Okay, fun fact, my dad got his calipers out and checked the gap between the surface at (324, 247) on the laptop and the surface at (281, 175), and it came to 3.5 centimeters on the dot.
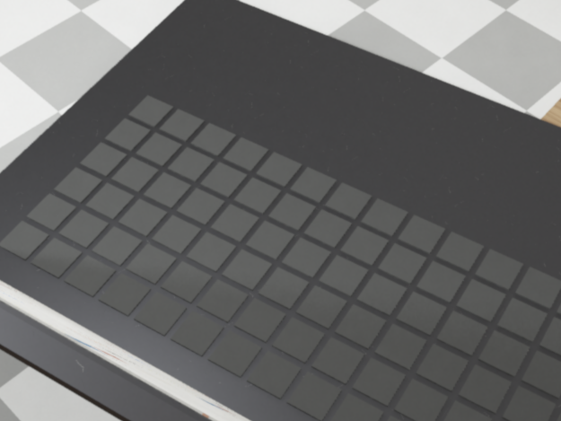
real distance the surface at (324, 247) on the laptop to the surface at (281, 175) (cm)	3.5
